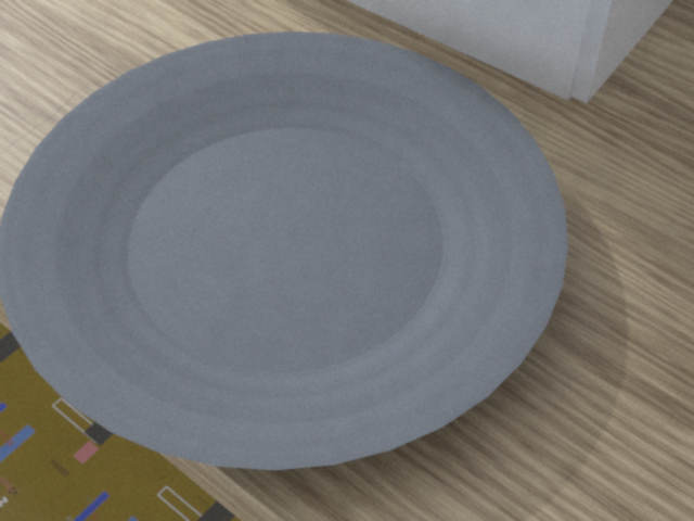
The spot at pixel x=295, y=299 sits 43 centimetres from the camera.
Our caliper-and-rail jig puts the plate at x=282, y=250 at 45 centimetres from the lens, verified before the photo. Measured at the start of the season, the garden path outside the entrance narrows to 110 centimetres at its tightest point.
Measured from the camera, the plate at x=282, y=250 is 45 centimetres away.
